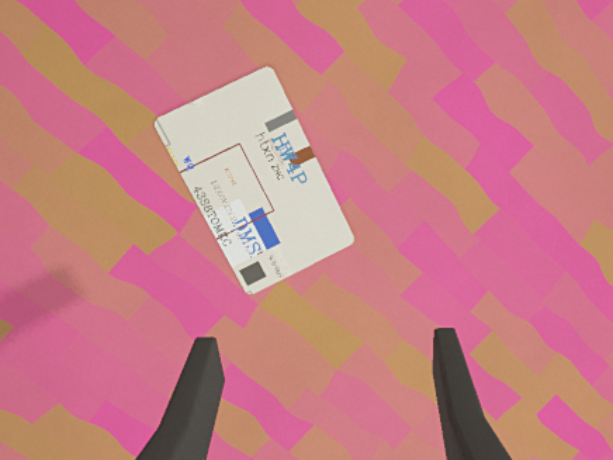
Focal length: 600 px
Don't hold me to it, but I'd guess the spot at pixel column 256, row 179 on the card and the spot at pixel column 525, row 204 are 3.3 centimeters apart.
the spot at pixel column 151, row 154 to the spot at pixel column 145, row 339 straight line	8.2 centimeters.
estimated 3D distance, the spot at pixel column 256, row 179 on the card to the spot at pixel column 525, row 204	12.6 centimeters.
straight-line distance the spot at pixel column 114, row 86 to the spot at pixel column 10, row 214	6.7 centimeters.
